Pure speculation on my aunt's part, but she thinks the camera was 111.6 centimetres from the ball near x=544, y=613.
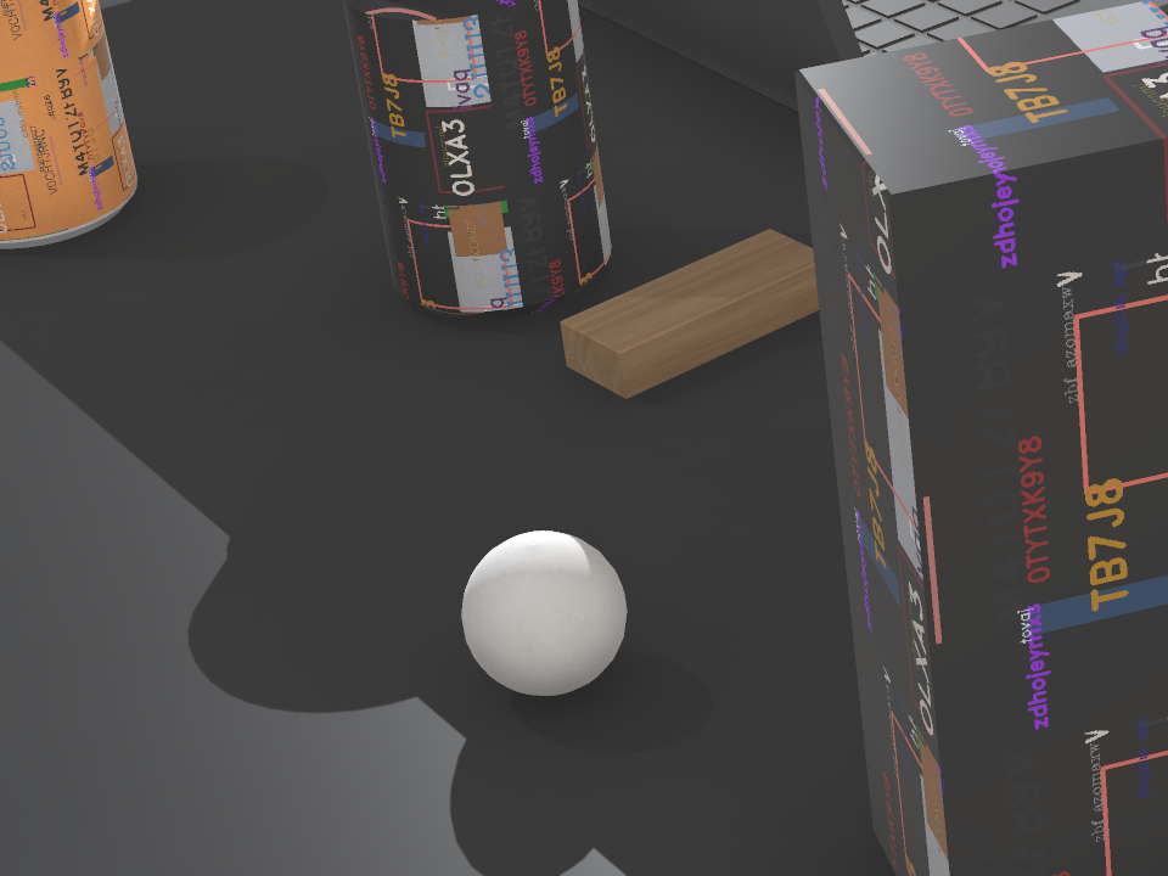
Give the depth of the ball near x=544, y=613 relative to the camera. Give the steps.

Actual size ≈ 3.9 cm
Edge pixels: (461, 613), (625, 613)
Apparent size = 625 − 461 = 164 px
Focal length ≈ 3170 px
Distance = focal length × actual size ÷ apparent size = 3170 × 3.9 ÷ 164 = 75.4 cm
